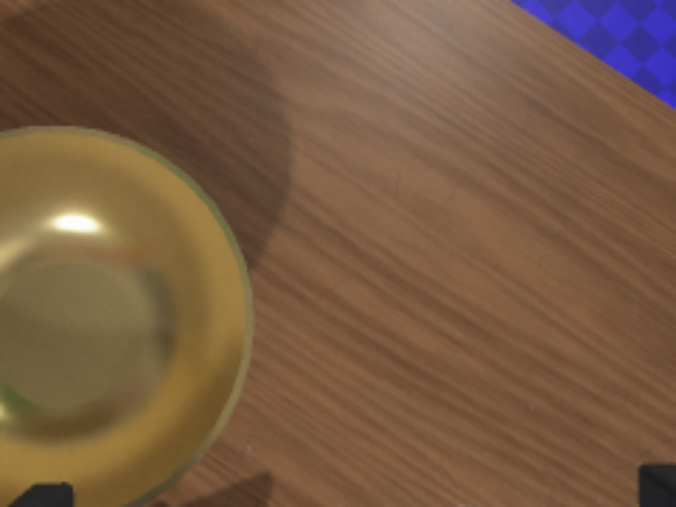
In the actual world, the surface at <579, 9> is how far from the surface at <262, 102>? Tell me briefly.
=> I'd say 16 centimeters.
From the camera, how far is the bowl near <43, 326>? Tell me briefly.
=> The depth is 35.7 centimeters.
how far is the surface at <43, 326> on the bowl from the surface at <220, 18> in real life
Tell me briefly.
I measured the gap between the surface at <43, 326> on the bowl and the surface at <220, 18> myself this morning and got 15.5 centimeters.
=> 15.5 centimeters, as you mentioned.
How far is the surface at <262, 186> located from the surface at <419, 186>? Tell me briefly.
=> 6.9 centimeters
